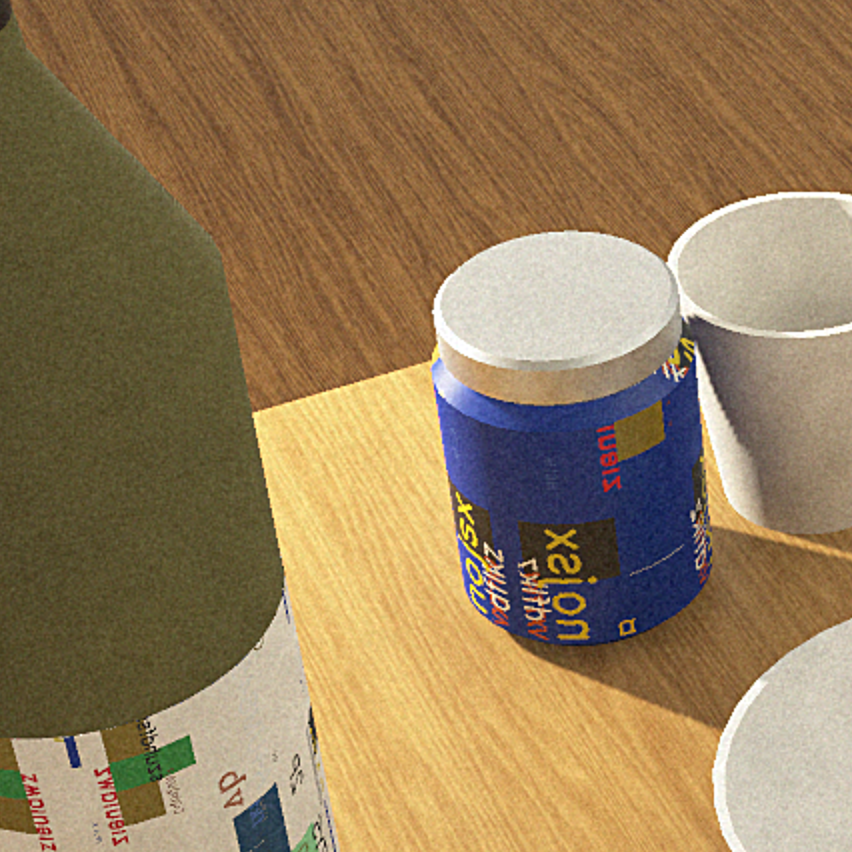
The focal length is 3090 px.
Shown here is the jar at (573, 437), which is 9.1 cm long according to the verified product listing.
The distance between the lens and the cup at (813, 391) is 68.6 cm.
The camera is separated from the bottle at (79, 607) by 47.7 cm.
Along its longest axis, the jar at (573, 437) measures 9.1 cm.
